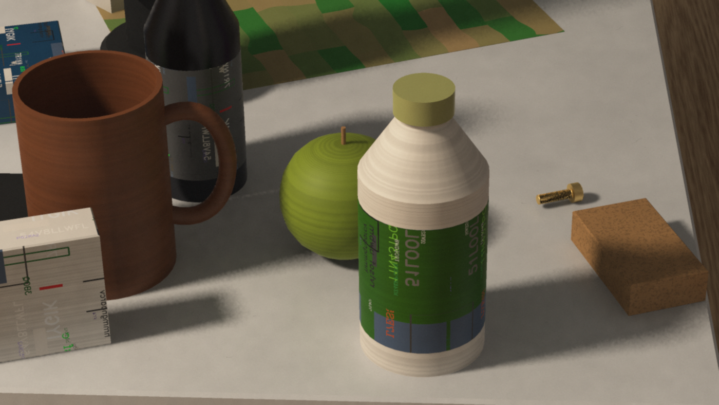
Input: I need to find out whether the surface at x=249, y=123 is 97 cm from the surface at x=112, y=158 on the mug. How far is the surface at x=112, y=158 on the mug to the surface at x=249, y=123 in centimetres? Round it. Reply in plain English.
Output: Estimated: 22 cm.
